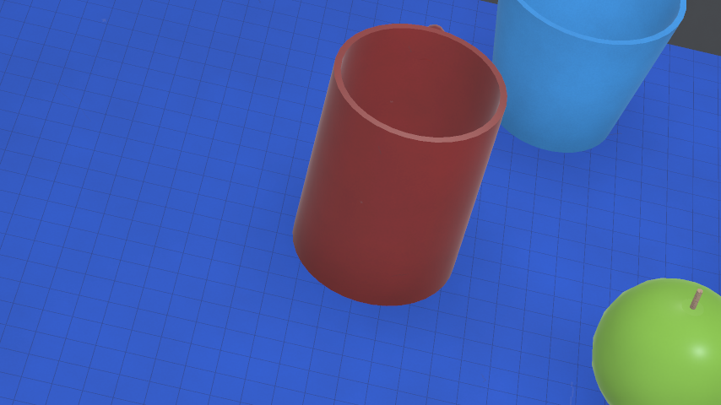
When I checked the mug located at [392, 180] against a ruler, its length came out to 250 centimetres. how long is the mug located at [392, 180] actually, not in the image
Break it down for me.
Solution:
250 centimetres can't be right, so I'll go by the picture.
Depth ≈ 94.8 cm
Edge pixels: (365, 302), (435, 25)
Size in pixels = √((435 - 365)² + (302 - 25)²) = 286 px
Focal length ≈ 2160 px
Actual size = depth · size in pixels / focal length = 94.8 · 286 / 2160 = 12.6 cm
